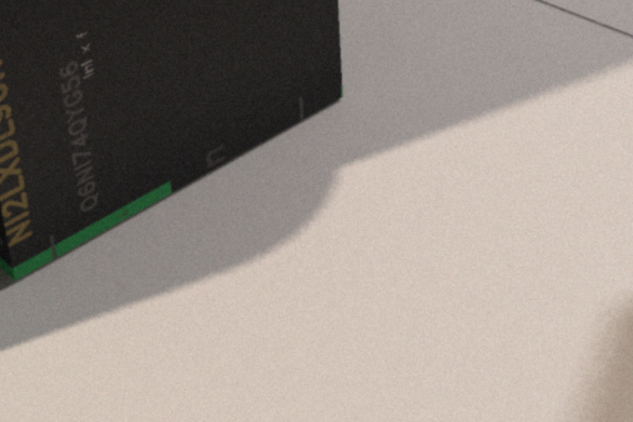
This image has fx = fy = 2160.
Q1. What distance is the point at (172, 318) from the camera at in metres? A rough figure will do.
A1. Approx. 0.45 meters

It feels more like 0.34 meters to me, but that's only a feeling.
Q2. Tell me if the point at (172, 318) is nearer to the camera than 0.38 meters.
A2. No

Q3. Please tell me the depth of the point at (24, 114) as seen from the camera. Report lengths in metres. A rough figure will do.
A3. Approx. 0.44 meters

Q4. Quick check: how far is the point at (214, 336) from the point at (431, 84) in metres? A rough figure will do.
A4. Approx. 0.1 meters

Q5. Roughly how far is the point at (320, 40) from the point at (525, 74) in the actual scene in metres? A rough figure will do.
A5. Approx. 0.05 meters

